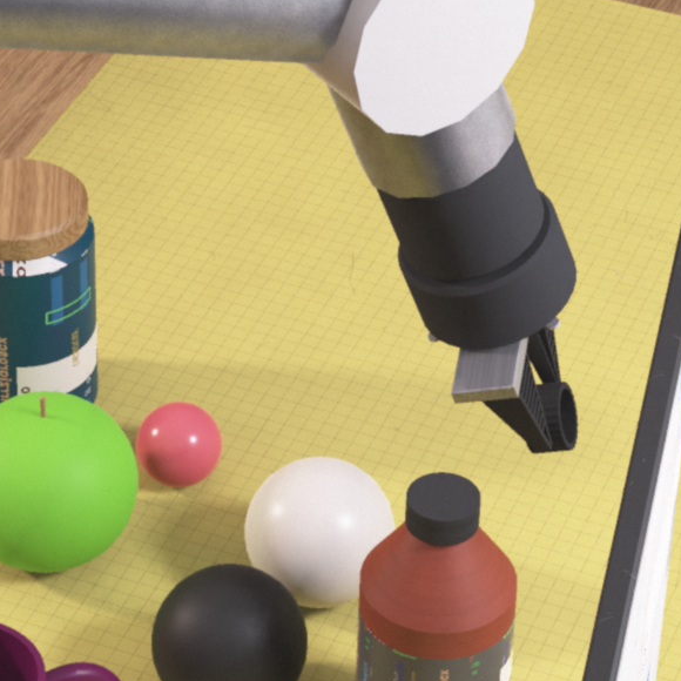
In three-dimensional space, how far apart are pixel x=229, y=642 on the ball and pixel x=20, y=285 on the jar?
0.22 metres
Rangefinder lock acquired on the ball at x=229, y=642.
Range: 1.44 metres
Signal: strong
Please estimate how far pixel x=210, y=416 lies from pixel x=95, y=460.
0.1 metres
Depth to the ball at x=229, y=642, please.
1.44 metres
